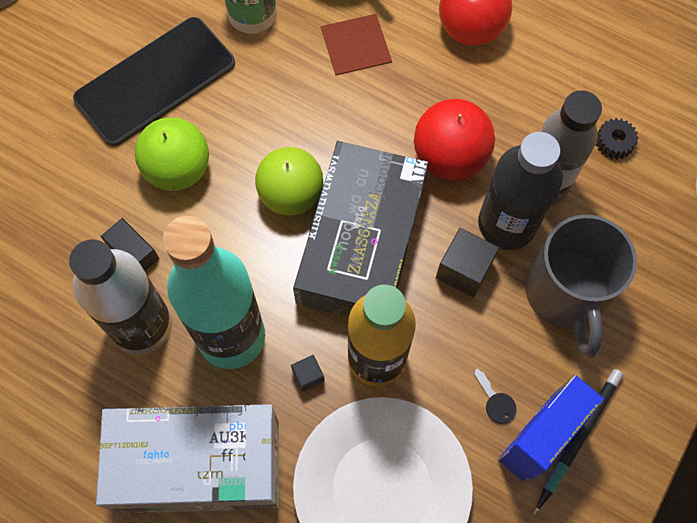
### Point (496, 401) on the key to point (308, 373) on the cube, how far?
About 0.163 m.

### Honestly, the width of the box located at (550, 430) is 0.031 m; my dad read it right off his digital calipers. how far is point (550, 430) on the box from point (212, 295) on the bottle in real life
About 0.268 m.

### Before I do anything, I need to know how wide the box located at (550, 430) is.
0.031 m.

